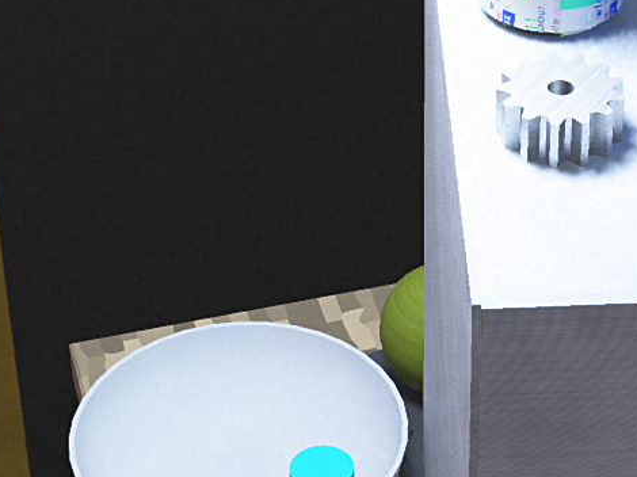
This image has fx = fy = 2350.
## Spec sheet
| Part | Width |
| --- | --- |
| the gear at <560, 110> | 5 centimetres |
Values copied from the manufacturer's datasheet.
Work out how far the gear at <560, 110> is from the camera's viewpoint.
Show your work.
True span ≈ 5.0 cm (as stated)
Edge pixels: (497, 107), (622, 113)
Span in the image = √((622 − 497)² + (113 − 107)²) = 125 px
Depth = focal length × true span / span in the image = 2350 × 5.0 / 125 = 94.0 cm
